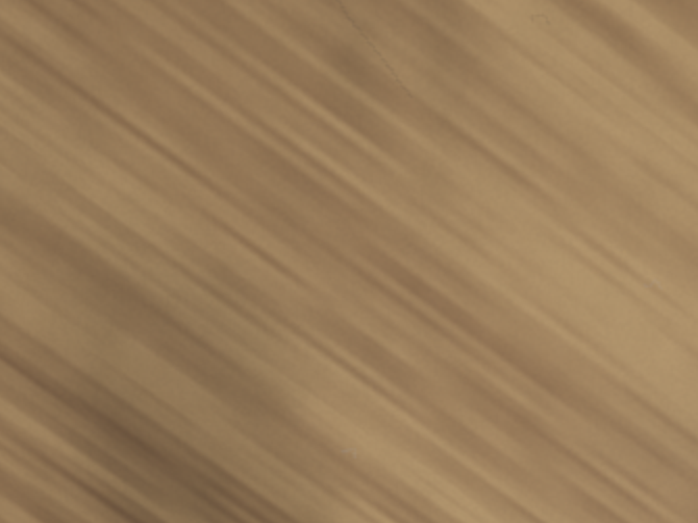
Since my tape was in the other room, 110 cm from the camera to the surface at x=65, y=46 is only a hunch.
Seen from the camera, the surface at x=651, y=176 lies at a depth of 13 cm.
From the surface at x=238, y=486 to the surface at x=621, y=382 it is 7 cm.
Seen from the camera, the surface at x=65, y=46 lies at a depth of 14 cm.
